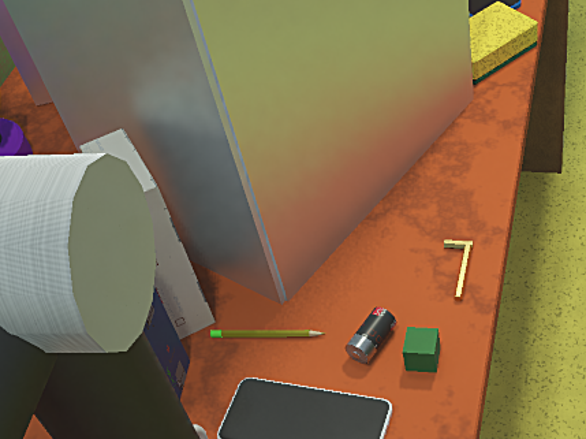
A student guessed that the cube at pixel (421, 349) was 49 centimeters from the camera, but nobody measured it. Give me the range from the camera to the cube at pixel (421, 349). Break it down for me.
Physical size ≈ 3.2 cm
Edges: (403, 348), (438, 350)
Size in pixels = √((438 − 403)² + (350 − 348)²) = 35 px
Focal length ≈ 910 px
Depth = focal length × physical size ÷ size in pixels = 910 × 3.2 ÷ 35 = 83.2 cm
